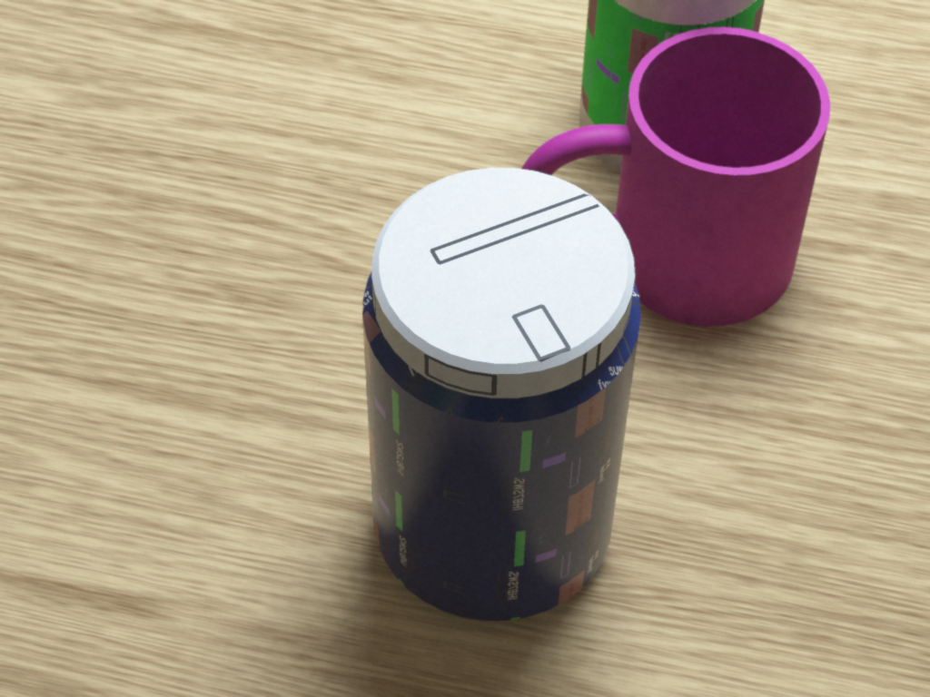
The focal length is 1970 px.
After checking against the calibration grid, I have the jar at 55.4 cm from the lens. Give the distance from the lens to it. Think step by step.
Distance = 55.4 cm (as stated)
There's nothing to calculate: the depth is 55.4 cm.
